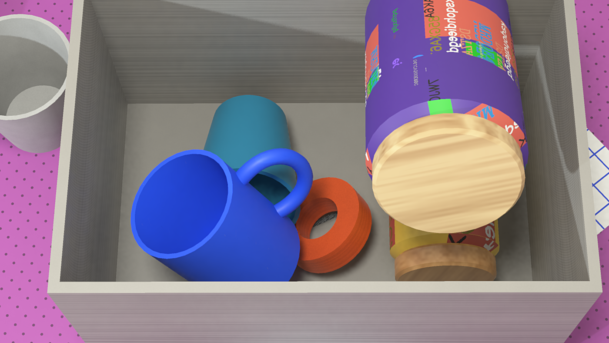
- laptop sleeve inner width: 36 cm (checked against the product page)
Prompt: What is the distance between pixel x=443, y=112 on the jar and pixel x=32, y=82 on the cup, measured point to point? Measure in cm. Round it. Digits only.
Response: 38

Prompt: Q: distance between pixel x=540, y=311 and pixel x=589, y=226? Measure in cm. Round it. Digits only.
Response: 6

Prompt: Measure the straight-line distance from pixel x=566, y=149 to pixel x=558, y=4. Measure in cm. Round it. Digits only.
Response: 9

